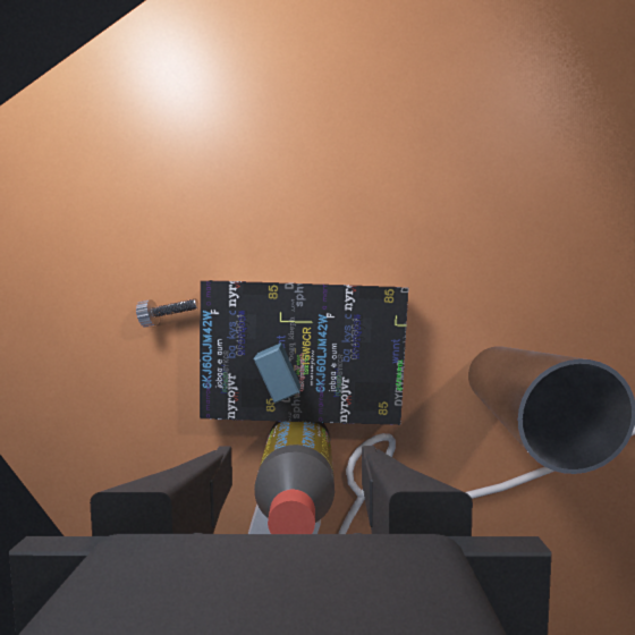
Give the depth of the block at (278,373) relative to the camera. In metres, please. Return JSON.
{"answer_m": 0.301}

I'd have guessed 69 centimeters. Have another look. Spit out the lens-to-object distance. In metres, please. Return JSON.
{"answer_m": 0.301}

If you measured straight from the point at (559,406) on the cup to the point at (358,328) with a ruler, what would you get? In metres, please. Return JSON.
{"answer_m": 0.172}

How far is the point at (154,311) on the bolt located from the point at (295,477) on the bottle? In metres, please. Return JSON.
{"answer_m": 0.186}

